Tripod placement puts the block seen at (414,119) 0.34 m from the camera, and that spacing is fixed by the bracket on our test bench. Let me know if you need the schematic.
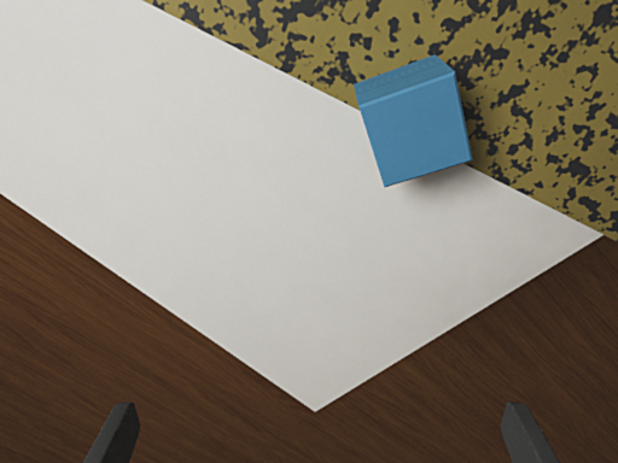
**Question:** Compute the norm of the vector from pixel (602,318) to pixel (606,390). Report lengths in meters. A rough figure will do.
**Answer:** Around 0.42 m.

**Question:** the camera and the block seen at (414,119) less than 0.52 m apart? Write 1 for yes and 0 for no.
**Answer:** 1

